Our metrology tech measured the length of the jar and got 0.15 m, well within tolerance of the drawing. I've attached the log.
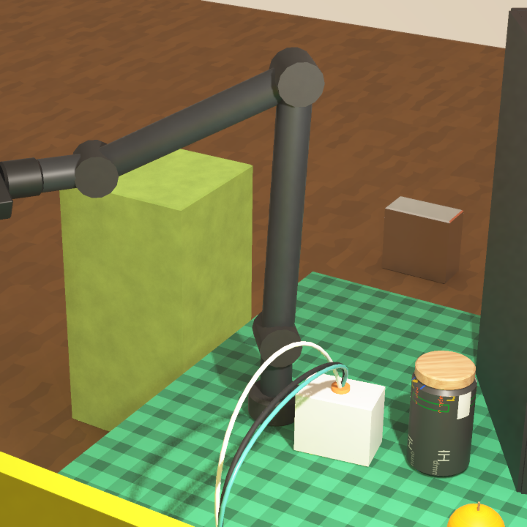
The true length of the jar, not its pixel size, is 0.15 m.
